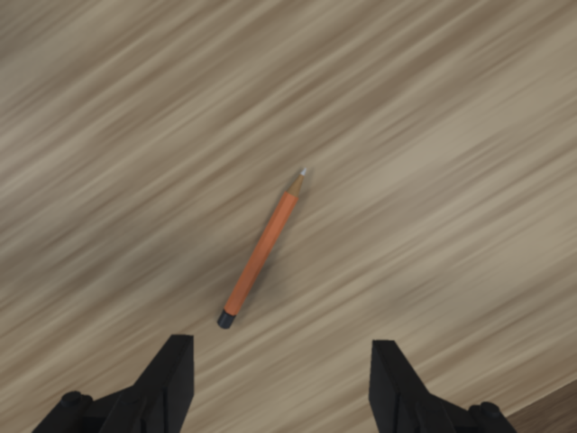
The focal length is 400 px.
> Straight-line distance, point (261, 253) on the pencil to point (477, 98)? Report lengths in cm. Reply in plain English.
Looks like 14.1 cm.
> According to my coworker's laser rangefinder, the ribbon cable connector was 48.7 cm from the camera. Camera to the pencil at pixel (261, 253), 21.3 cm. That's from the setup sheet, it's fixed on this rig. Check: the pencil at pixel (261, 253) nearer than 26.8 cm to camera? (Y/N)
Y
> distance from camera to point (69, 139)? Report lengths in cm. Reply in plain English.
It's 21 cm away.
